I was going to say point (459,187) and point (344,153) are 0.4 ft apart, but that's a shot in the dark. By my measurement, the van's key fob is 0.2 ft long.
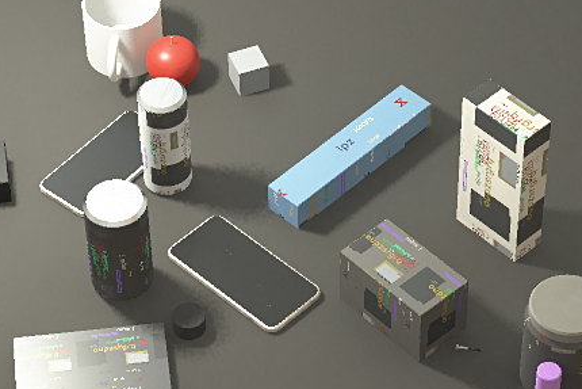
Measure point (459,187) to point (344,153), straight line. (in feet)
0.5 ft
